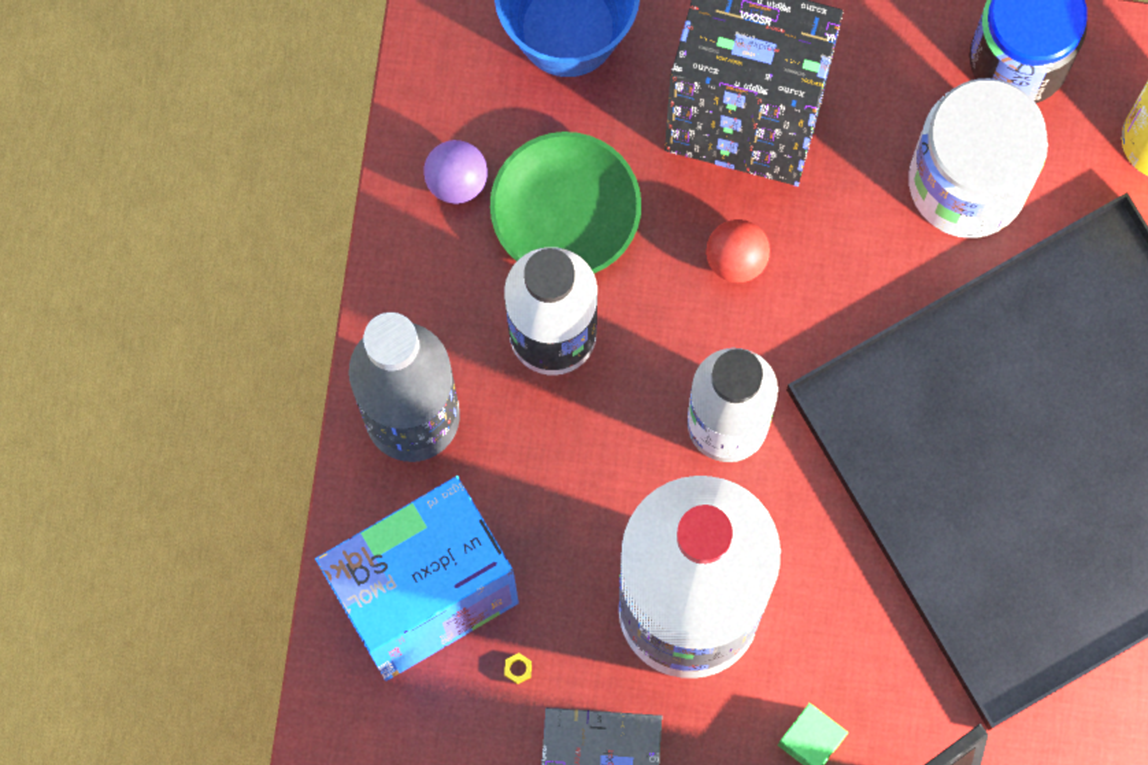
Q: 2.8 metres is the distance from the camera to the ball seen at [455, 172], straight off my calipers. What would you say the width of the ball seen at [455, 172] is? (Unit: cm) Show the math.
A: Distance ≈ 280.0 cm (given)
Opposite edges: (433, 150), (477, 193)
Apparent span = √((477 − 433)² + (193 − 150)²) = 62 px
Focal length ≈ 3390 px
Actual span = distance × apparent span ÷ focal length = 280.0 × 62 ÷ 3390 = 5.1 cm
